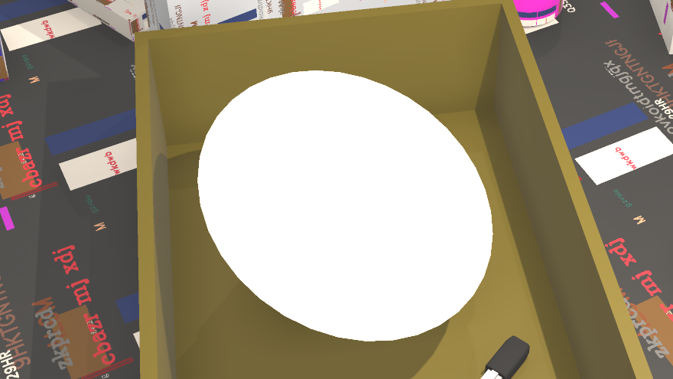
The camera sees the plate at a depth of 85.2 centimeters.
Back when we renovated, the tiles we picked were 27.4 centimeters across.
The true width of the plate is 20.8 centimeters.
